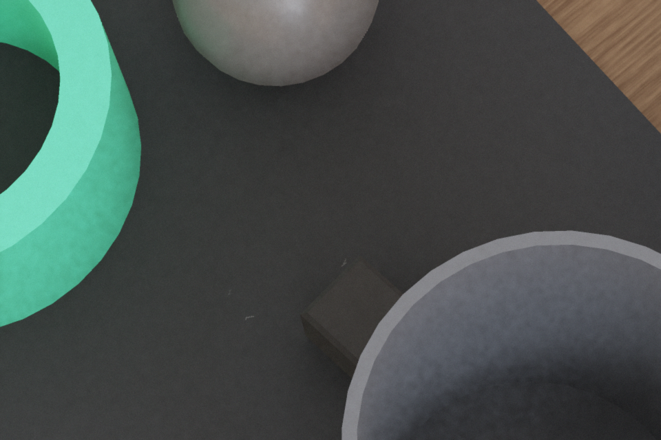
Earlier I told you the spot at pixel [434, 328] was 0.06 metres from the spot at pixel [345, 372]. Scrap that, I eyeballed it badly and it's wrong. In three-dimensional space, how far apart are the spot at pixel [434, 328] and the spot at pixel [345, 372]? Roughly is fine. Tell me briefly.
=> Roughly 0.09 metres in a straight line.
